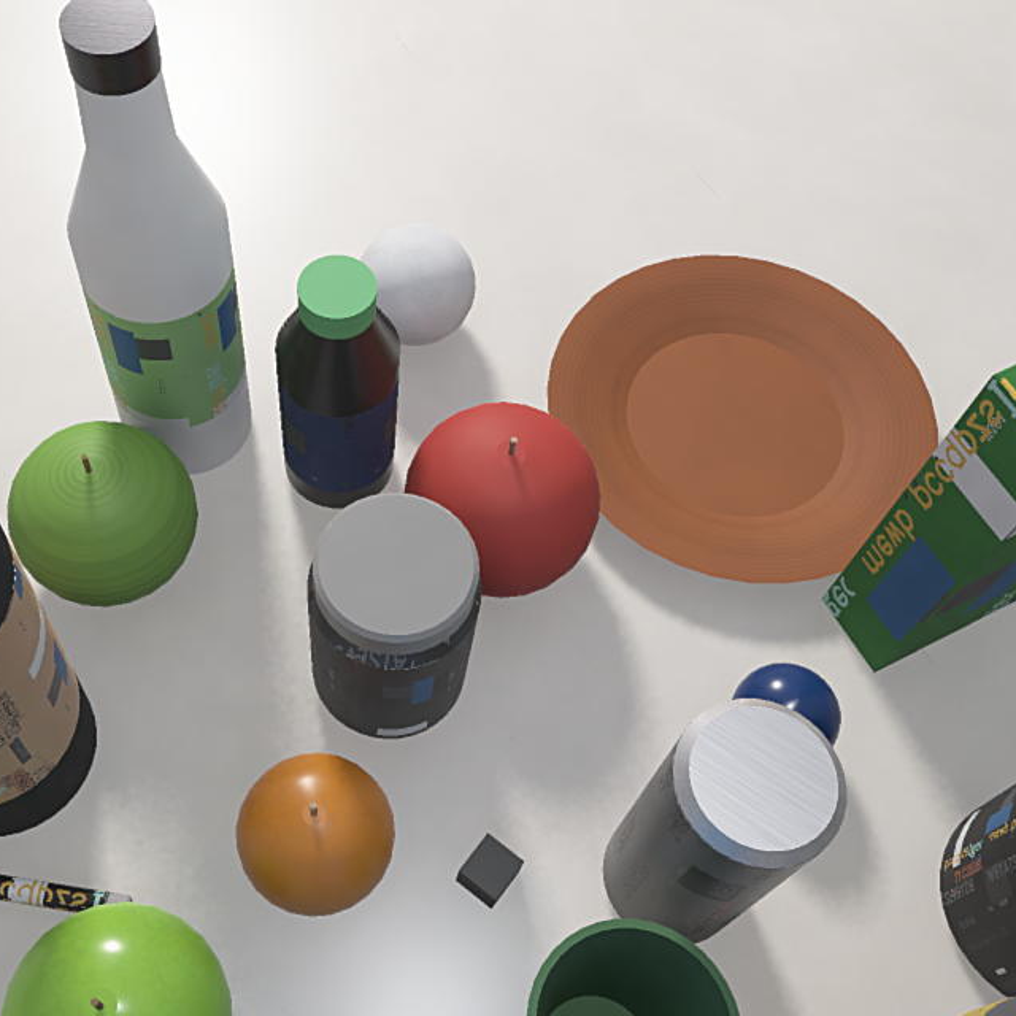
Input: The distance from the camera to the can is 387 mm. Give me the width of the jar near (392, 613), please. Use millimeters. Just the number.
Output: 61
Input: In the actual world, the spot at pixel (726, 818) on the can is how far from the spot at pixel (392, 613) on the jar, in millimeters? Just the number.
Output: 130
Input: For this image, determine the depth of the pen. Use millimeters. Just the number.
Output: 494
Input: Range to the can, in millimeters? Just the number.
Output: 387
